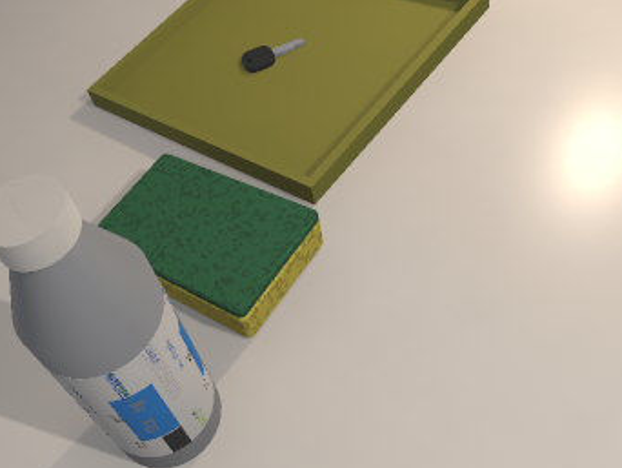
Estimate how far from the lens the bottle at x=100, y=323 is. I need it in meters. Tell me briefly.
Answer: Looks like 0.219 m.
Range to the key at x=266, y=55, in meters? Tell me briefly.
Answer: It's roughly 0.475 m from the lens.
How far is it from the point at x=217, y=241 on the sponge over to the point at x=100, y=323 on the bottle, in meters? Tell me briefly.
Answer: I get 0.137 m.
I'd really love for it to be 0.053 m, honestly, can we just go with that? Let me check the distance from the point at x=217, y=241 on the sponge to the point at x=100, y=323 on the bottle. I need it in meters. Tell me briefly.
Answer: Around 0.137 m.
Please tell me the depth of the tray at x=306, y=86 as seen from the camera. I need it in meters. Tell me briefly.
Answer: Roughly 0.454 m.
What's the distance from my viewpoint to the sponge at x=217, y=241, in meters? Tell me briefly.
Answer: Close to 0.352 m.
